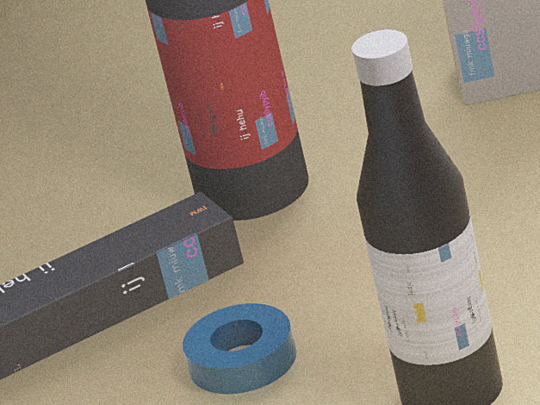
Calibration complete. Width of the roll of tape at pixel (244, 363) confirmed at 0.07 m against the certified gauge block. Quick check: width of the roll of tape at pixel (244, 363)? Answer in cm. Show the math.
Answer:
Real size = 7.0 cm (your figure)
Answer: 7.0 cm
